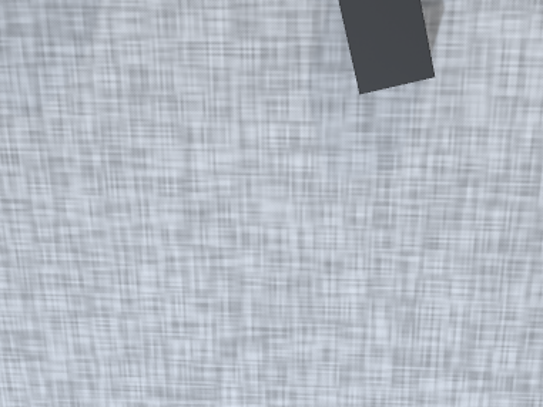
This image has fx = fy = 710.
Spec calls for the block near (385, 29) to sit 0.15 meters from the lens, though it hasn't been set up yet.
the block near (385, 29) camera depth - 0.207 meters
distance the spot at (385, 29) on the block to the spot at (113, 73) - 0.092 meters
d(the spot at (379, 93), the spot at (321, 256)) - 0.062 meters
